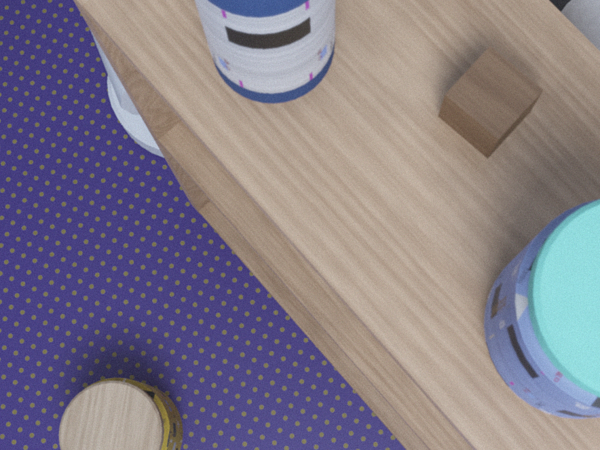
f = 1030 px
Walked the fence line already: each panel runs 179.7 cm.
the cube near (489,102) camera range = 45.2 cm.
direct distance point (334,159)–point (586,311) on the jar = 16.1 cm.
